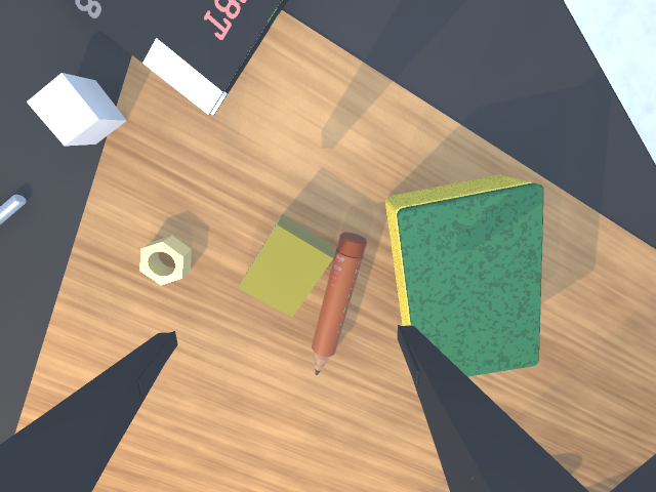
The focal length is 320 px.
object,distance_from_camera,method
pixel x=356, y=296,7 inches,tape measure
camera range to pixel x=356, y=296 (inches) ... 7
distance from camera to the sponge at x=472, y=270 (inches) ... 5
